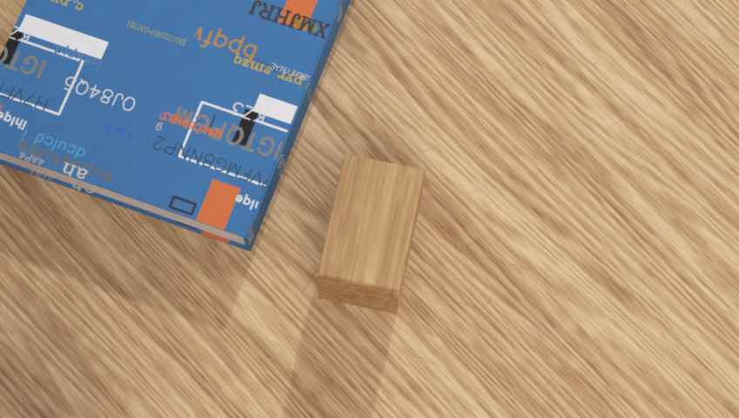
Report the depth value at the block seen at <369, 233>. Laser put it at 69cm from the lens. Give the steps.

Depth = 69.0 cm, as given
Answer: 69.0 cm
